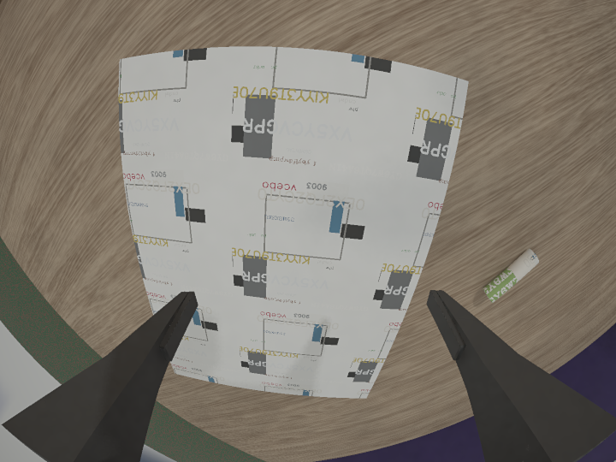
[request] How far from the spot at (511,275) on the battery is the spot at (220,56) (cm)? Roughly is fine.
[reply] 24cm
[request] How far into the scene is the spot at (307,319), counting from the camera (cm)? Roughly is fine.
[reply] 21cm
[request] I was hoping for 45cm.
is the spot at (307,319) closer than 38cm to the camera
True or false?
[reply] True
